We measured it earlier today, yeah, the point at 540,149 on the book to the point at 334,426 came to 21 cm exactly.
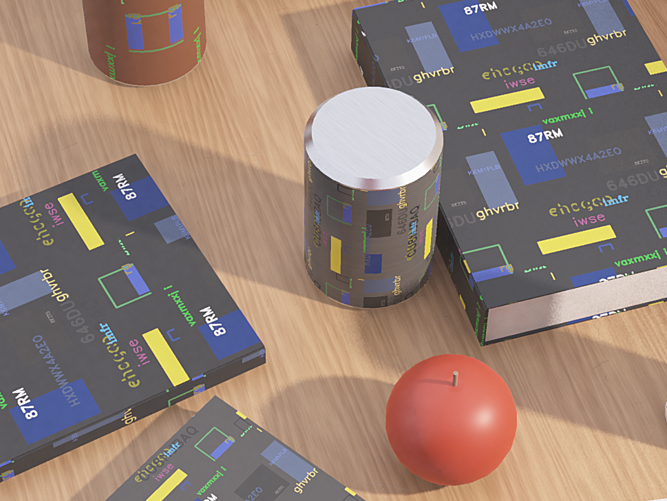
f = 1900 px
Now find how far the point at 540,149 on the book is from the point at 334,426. 21 cm
